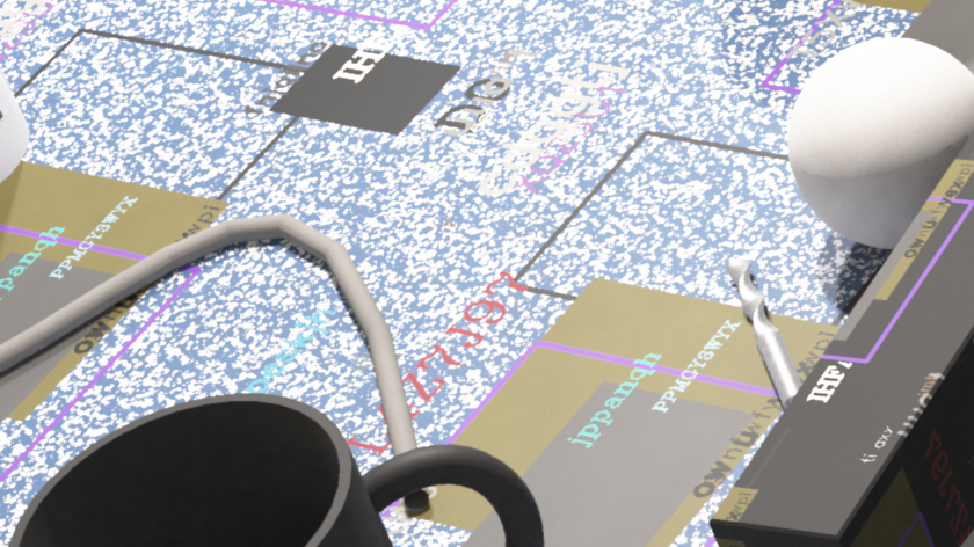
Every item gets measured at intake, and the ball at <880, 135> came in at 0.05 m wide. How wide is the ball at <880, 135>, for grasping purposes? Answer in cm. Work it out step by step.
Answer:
Real size = 5.0 cm (from the question)
Answer: 5.0 cm
